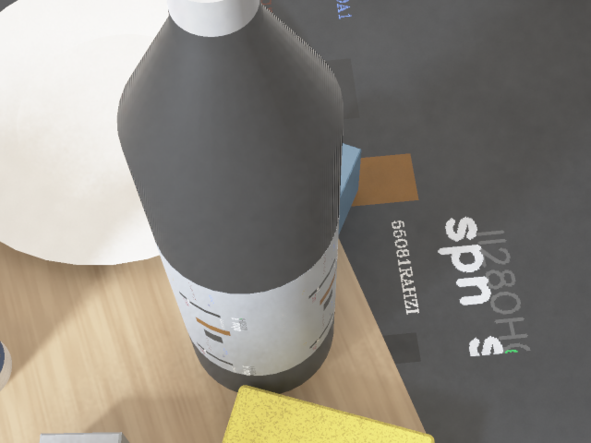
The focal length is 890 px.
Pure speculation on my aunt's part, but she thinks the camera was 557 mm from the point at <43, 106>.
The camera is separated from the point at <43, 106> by 628 mm.
